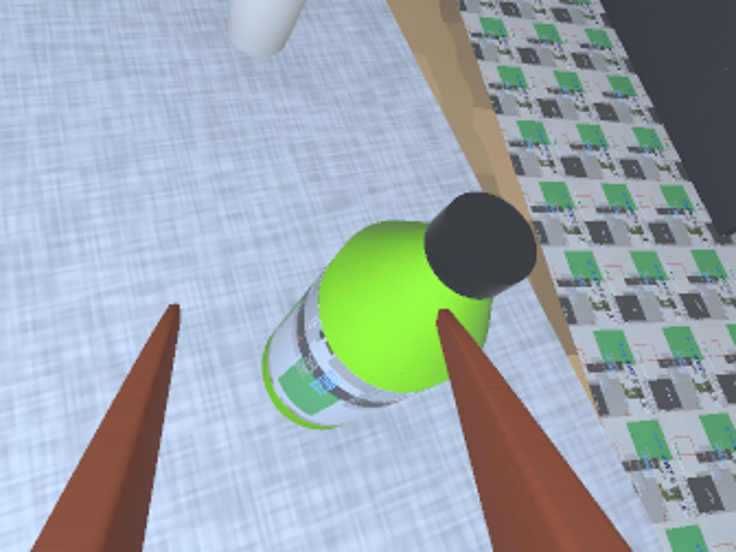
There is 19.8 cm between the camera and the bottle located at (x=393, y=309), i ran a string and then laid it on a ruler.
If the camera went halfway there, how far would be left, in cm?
9.9 cm
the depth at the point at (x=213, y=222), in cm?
34 cm
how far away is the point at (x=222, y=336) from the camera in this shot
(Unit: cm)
31.9 cm
